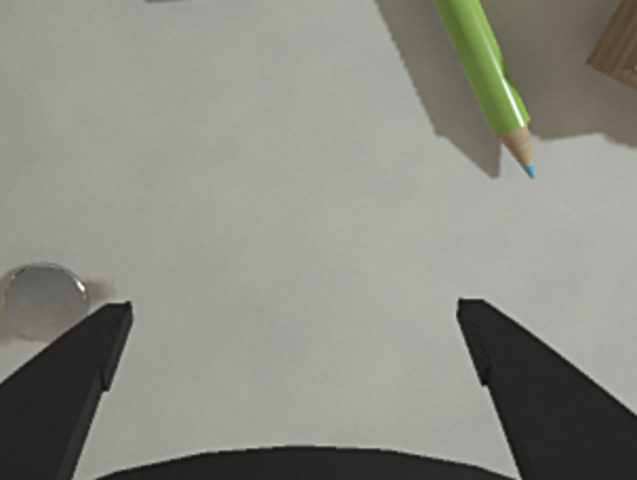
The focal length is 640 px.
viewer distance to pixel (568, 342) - 18 cm
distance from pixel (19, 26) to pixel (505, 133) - 12 cm
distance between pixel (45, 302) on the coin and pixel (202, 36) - 8 cm
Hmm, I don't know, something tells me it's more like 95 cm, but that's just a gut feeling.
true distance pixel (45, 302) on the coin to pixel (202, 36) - 8 cm
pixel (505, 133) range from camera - 15 cm
